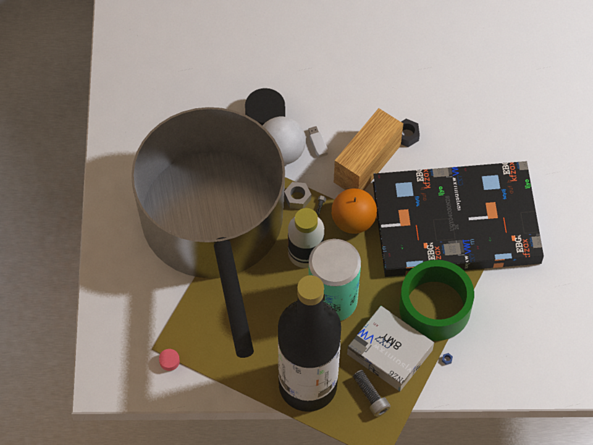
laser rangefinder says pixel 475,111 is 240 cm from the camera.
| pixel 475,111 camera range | 240 cm. |
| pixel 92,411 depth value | 219 cm. |
